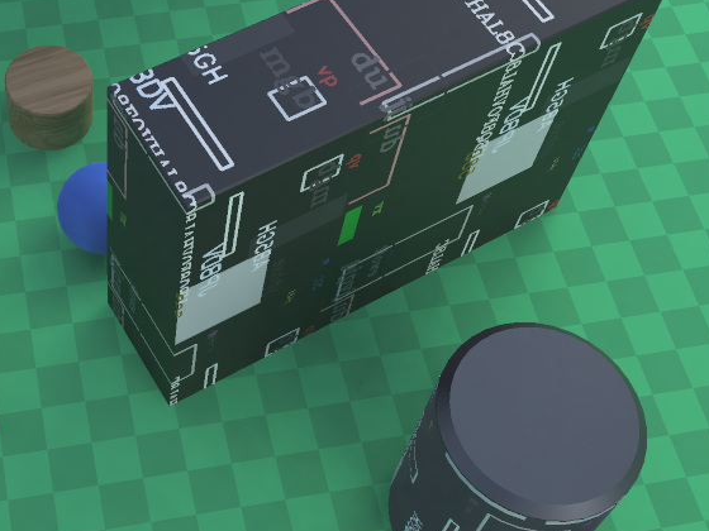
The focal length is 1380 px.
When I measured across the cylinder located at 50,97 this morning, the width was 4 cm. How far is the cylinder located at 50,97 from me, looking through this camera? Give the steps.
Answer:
Physical size ≈ 4.0 cm (from the question)
Endpoints: (6, 97), (91, 97)
Size in pixels = 91 − 6 = 85 px
Distance = focal length × physical size / size in pixels = 1380 × 4.0 / 85 = 64.9 cm
